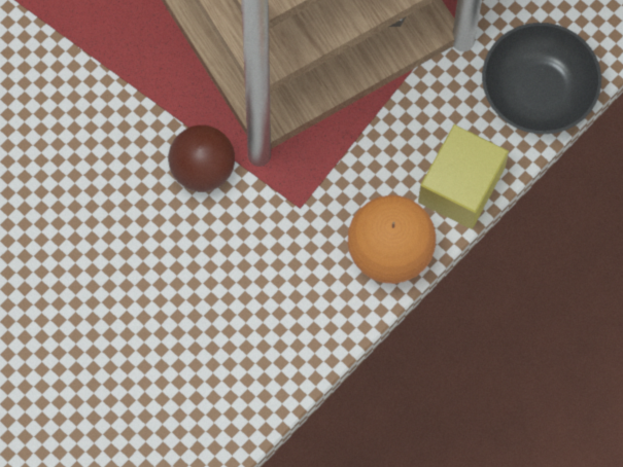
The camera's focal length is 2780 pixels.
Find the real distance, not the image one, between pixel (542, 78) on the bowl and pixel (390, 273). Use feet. 0.8
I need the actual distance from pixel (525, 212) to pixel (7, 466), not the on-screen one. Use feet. 3.3
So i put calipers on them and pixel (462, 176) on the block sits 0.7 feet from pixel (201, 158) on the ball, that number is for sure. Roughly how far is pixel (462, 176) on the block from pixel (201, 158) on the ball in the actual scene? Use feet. 0.7
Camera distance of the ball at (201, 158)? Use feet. 7.4
